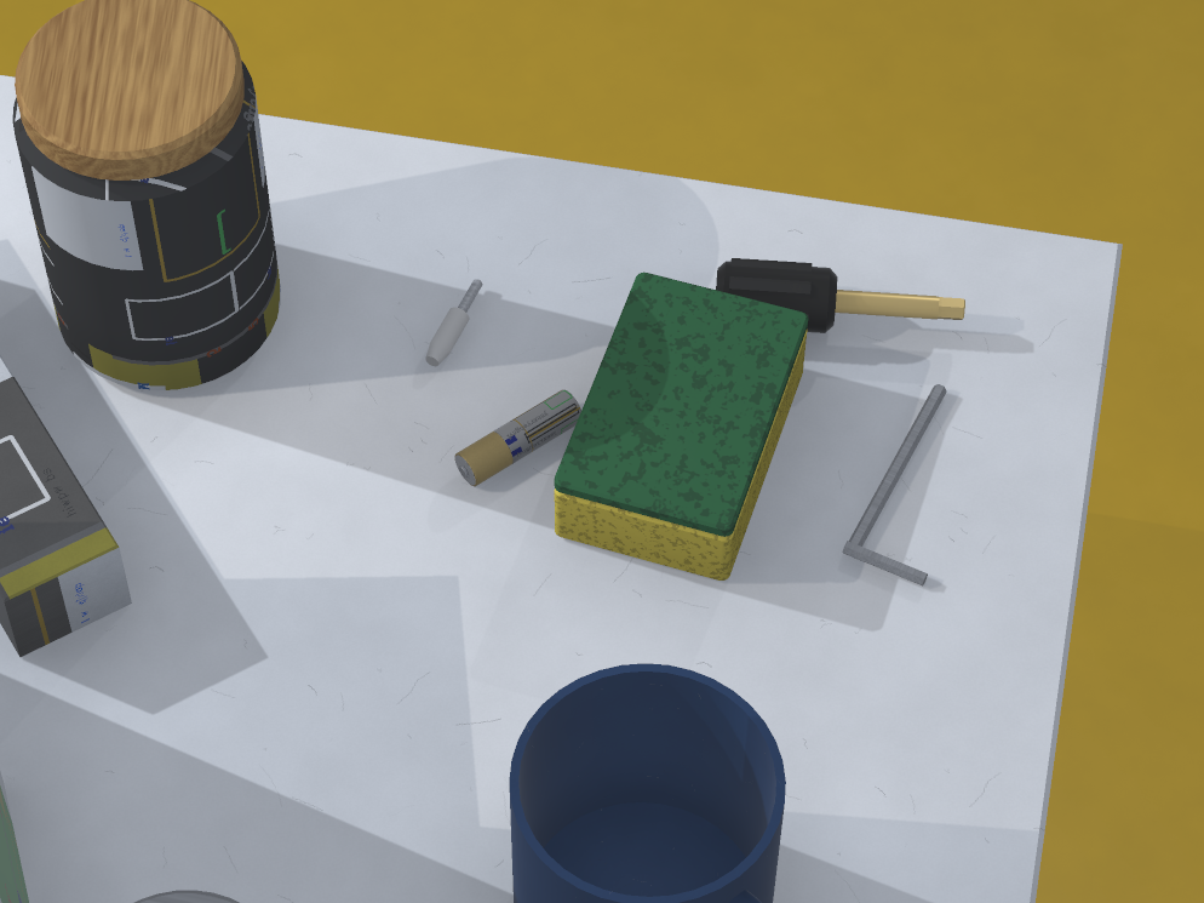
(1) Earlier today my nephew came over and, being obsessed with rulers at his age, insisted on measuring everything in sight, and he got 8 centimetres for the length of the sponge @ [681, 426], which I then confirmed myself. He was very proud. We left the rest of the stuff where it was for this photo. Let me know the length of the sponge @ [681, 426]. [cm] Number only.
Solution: 8
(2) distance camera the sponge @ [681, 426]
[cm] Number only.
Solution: 81
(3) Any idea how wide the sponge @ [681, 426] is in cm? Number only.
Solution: 5
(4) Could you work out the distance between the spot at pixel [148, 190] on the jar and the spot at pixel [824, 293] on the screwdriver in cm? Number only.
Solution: 19
